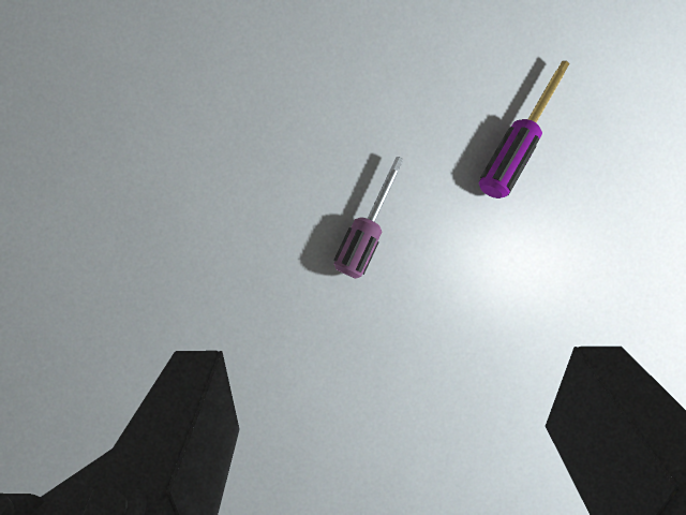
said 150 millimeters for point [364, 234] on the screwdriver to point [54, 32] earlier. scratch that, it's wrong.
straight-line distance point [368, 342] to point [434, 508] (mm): 155
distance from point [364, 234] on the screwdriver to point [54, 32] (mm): 211
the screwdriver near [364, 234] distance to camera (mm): 267
